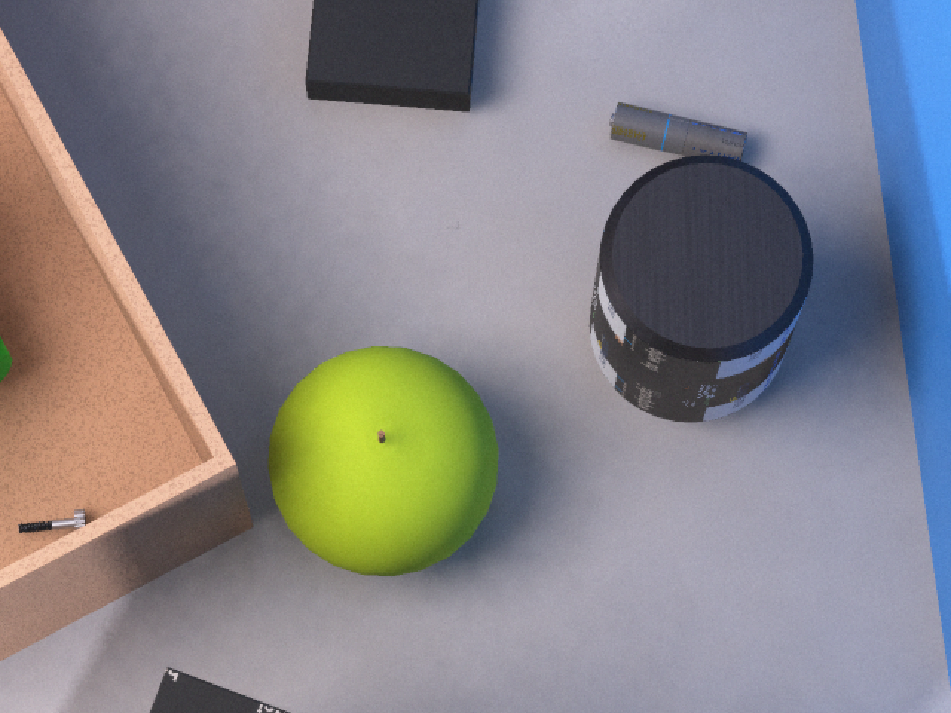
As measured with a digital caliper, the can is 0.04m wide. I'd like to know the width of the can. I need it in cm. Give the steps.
Real size ≈ 4.0 cm (your figure)
No estimate is needed, so the answer is 4.0 cm.
